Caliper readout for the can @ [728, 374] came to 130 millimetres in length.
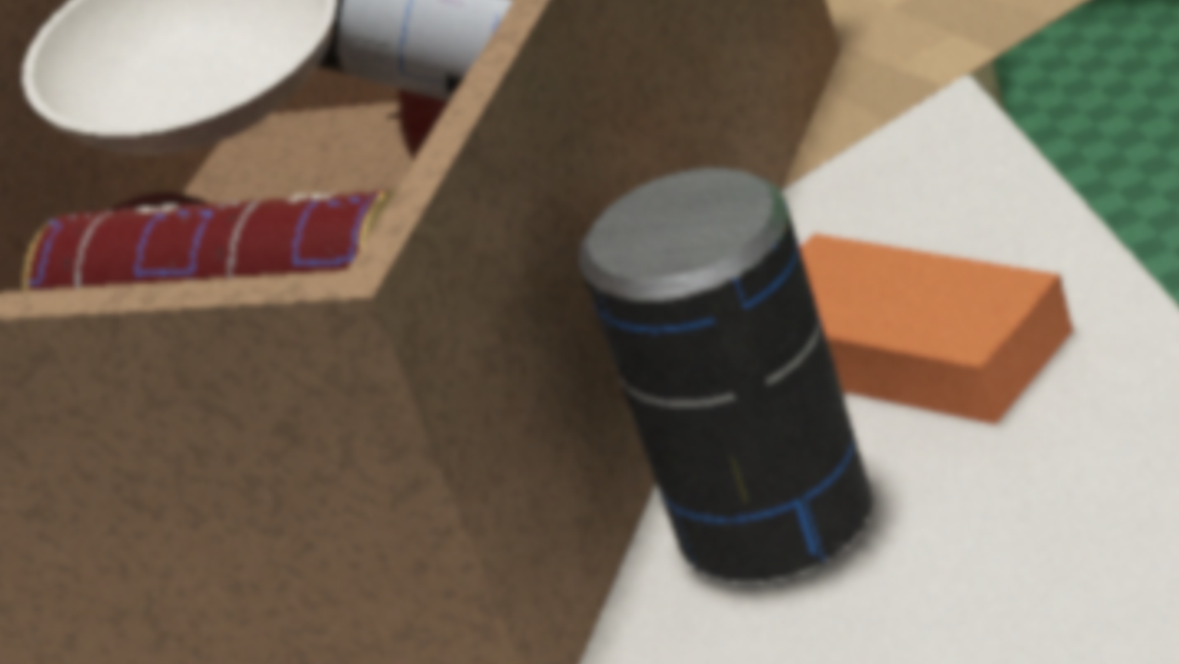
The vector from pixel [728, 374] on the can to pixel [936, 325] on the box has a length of 120 millimetres.
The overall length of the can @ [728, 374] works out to 130 millimetres.
